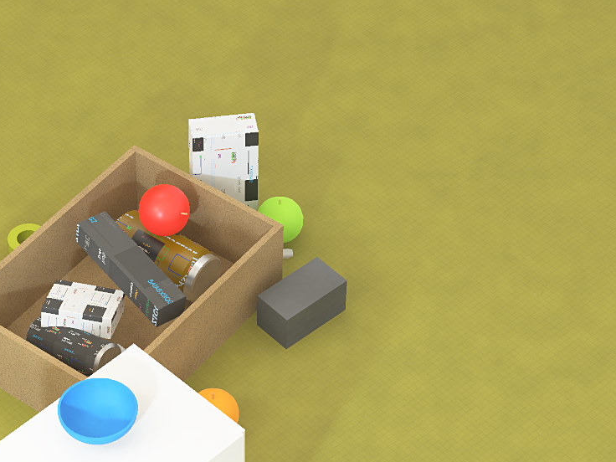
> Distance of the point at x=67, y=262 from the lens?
3.2 m
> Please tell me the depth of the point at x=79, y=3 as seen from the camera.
3.6 m
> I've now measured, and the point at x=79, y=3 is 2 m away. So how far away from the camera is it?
2 m
